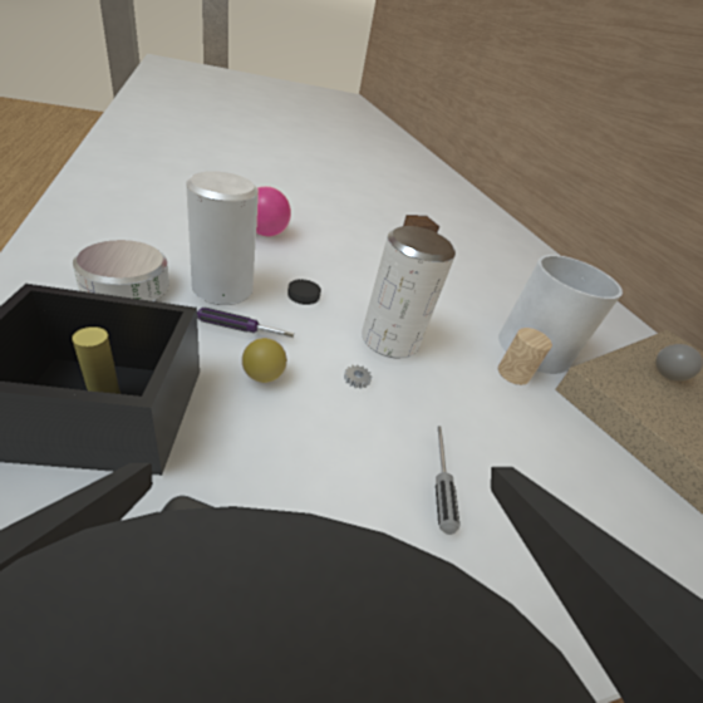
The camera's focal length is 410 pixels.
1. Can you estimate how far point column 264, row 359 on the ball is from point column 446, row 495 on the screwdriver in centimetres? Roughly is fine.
Going straight from point column 446, row 495 on the screwdriver to point column 264, row 359 on the ball covers 18 centimeters.
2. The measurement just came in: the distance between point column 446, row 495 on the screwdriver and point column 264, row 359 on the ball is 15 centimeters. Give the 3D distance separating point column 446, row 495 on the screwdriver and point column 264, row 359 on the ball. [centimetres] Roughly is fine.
Measured point to point, point column 446, row 495 on the screwdriver and point column 264, row 359 on the ball are 15 centimeters apart.
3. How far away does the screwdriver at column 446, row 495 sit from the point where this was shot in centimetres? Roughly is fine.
Along the camera's viewing axis, the screwdriver at column 446, row 495 is 25 centimeters out.
